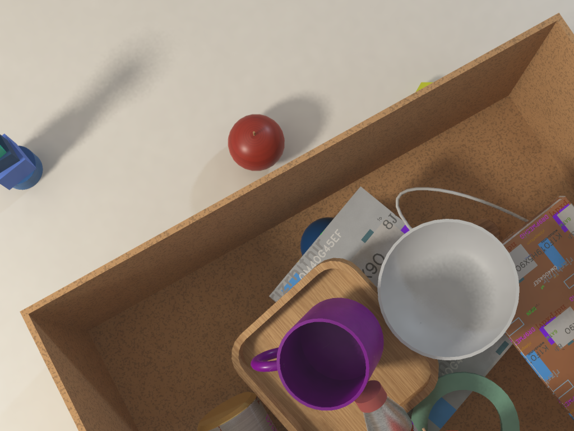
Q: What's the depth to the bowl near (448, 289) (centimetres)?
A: about 87.2 centimeters
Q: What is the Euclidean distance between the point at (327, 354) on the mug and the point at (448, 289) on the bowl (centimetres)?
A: about 14 centimeters
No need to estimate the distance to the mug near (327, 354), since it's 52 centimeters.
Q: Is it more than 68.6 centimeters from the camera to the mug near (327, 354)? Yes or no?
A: no
